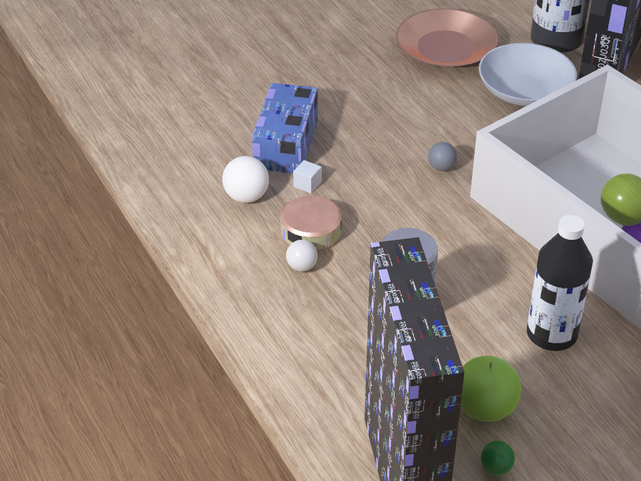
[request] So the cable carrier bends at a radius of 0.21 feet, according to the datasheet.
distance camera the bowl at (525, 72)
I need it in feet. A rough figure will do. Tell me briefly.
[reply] I'd estimate 7 feet.
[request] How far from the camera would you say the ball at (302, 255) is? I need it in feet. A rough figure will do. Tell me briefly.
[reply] The camera is 6 feet from the ball at (302, 255).
